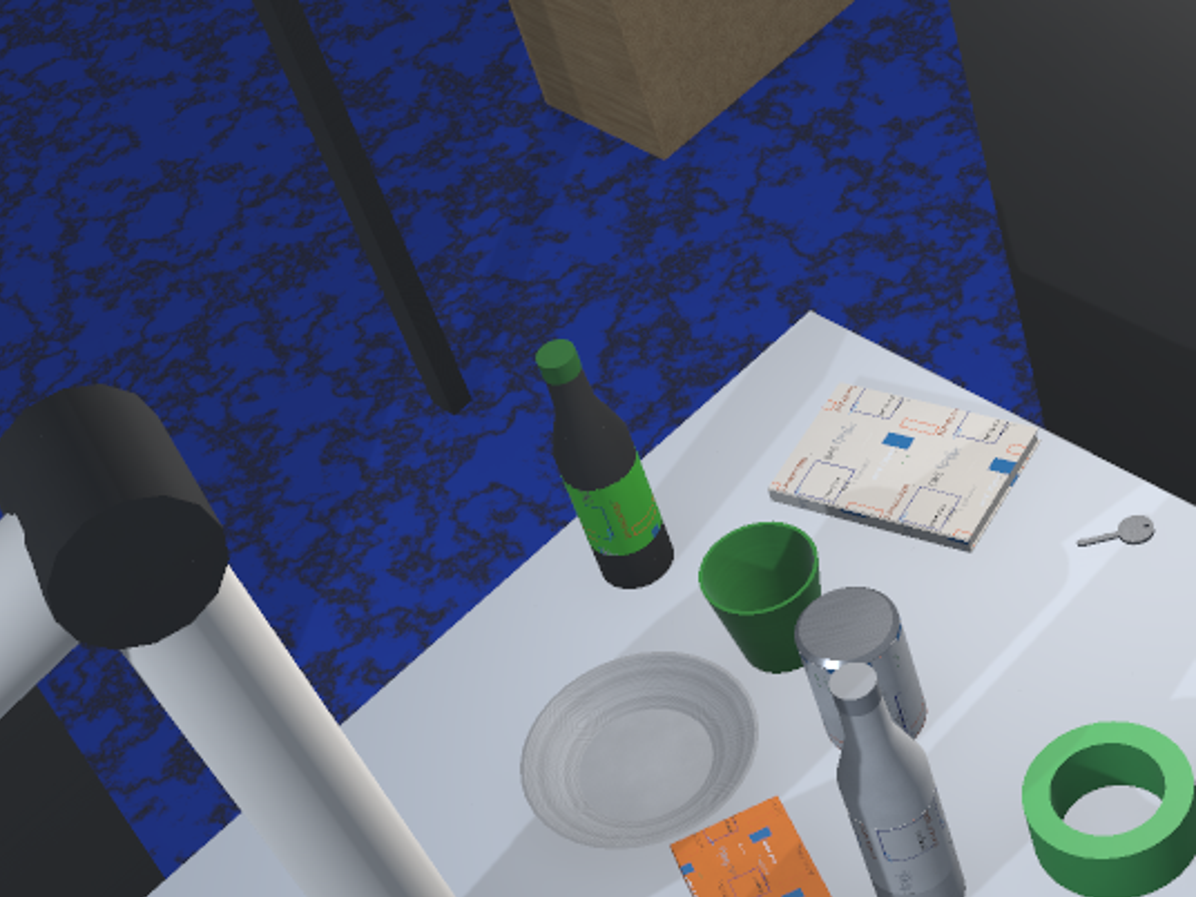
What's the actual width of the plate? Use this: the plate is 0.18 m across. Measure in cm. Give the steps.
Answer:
Real span ~ 18.0 cm (as stated)
So the width is 18.0 cm.
